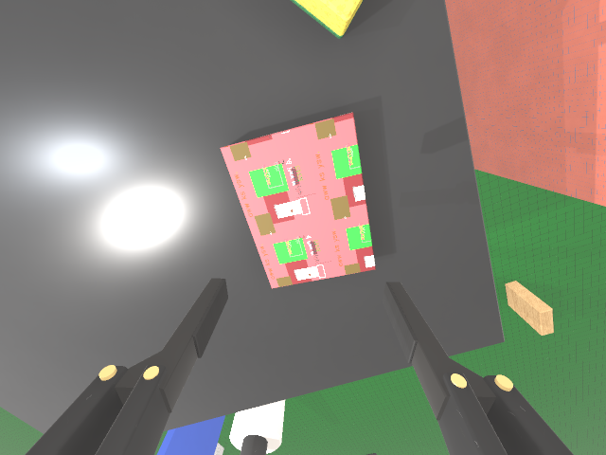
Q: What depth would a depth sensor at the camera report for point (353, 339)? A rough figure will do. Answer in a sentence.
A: It's roughly 33 centimeters from the lens.
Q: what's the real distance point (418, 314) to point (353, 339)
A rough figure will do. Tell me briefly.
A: roughly 25 centimeters
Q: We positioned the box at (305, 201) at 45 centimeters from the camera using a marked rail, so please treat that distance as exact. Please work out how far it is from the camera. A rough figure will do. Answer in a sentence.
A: No need to estimate: it's 45 centimeters.
